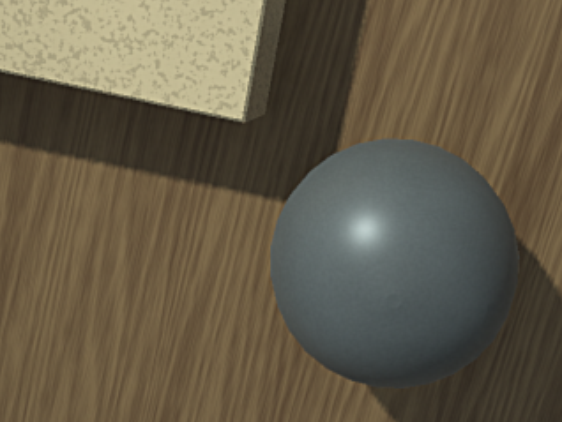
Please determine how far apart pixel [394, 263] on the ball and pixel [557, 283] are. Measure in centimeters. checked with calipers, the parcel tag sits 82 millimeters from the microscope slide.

8.7

